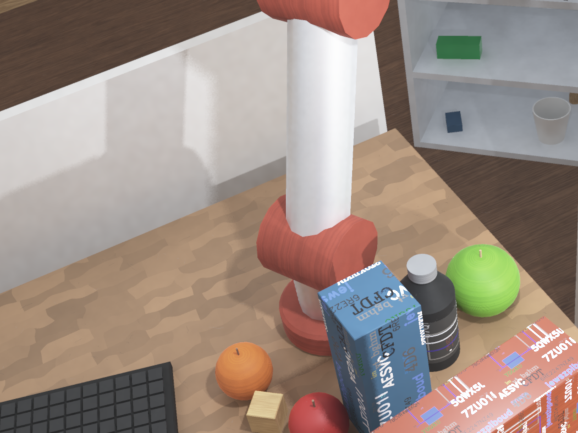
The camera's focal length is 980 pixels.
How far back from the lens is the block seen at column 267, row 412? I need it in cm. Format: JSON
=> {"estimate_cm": 103}
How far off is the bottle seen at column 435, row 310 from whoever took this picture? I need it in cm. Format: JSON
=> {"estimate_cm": 100.4}
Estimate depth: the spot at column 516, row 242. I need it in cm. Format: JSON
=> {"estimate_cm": 211.6}
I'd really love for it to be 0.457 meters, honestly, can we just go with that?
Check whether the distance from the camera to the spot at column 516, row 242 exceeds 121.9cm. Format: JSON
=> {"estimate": true}
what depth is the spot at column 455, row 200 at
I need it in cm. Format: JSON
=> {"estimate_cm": 125.8}
